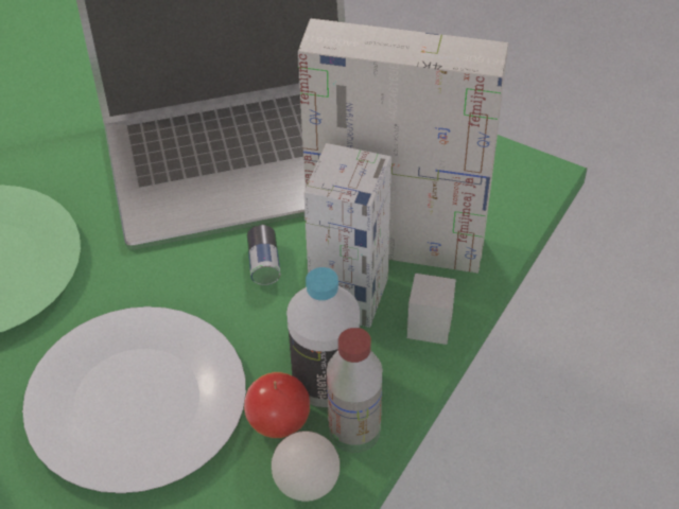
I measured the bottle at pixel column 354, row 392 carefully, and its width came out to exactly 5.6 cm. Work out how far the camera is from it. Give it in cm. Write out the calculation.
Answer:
Real size = 5.6 cm, as given
Edge pixels: (328, 390), (381, 390)
Size in the image = 381 - 328 = 53 px
Focal length: about 1120 px
Depth = focal length * real size / size in the image = 1120 * 5.6 / 53 = 118.3 cm
